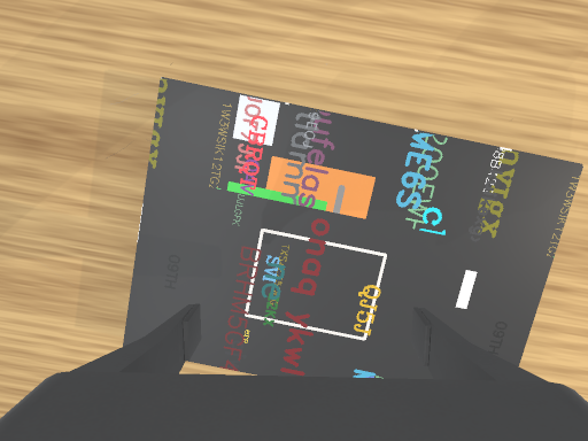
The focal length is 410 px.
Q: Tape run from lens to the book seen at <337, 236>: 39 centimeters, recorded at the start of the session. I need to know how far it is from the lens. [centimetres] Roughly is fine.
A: 39
